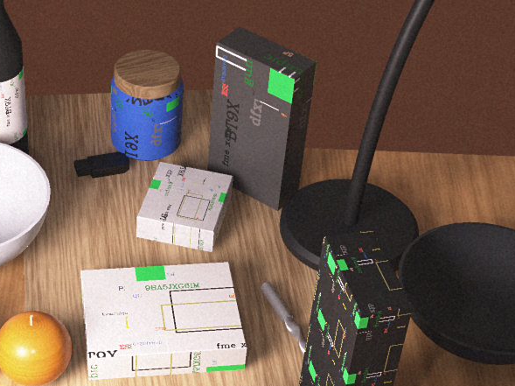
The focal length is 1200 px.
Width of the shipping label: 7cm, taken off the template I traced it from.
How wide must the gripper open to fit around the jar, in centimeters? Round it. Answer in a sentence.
The jar measures 7cm across.
